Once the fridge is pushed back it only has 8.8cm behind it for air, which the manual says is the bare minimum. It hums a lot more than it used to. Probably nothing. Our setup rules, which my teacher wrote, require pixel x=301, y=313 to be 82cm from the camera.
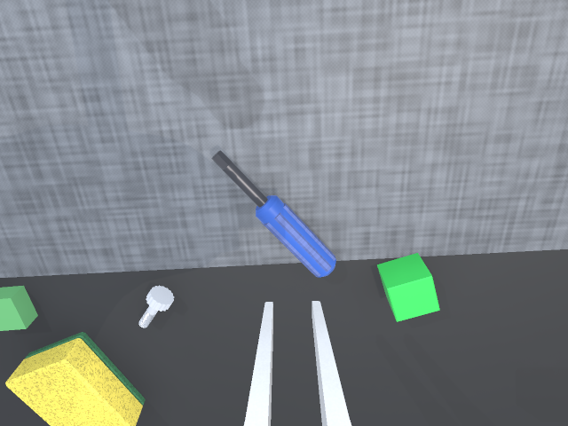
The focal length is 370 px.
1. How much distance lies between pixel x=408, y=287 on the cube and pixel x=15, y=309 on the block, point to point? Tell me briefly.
About 29cm, straight-line.
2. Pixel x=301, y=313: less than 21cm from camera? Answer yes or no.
No.
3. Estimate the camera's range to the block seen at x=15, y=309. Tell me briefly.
The depth is 28.2cm.
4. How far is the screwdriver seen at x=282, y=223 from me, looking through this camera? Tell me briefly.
I'd say 24.5cm.
